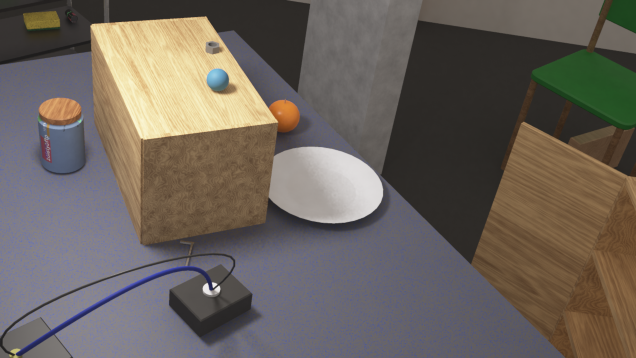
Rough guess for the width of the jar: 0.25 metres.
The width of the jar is 0.08 metres.
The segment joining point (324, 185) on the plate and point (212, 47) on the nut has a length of 0.35 metres.
